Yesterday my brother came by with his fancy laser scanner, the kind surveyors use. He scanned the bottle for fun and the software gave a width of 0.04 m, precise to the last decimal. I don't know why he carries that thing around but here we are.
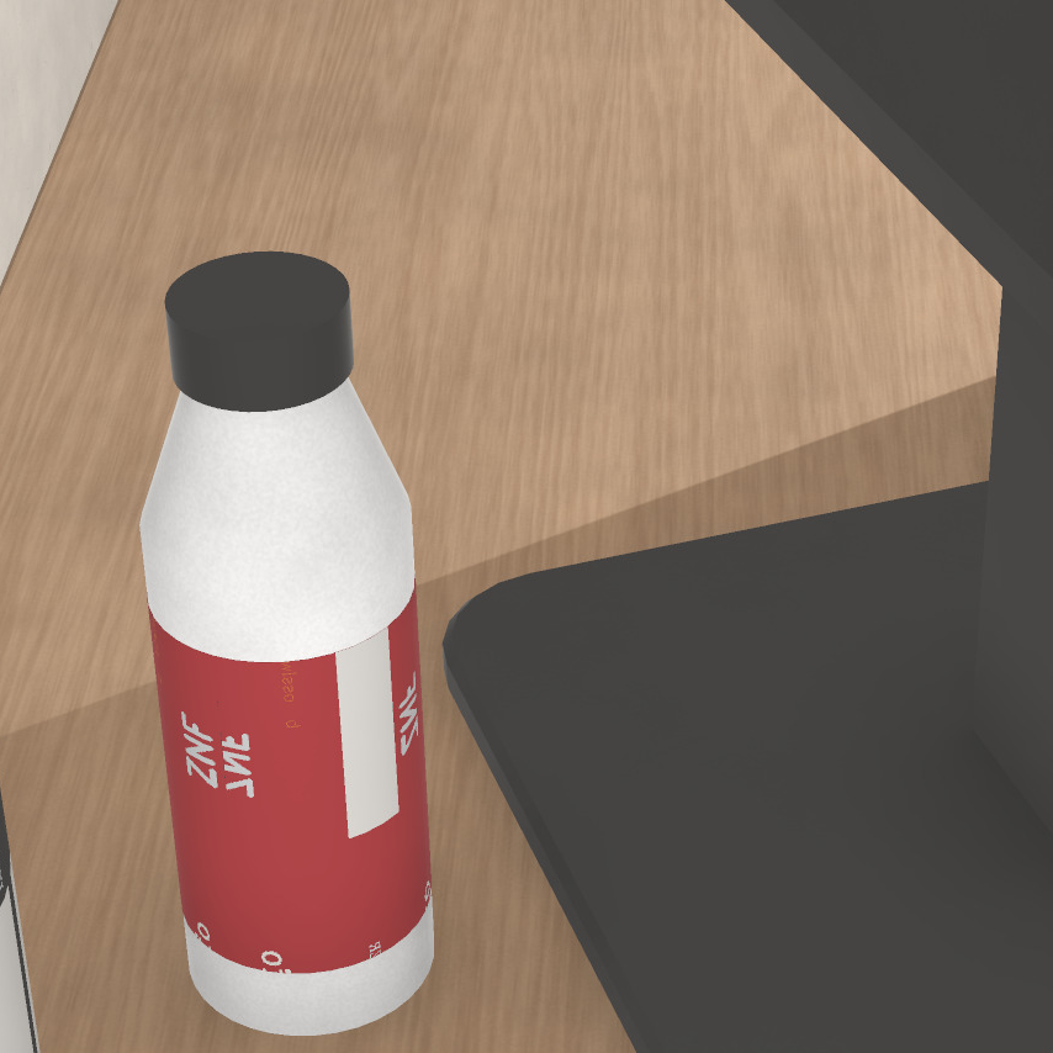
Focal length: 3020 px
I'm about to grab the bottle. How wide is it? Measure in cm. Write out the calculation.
Real size = 4.0 cm, as given
So the width is 4.0 cm.
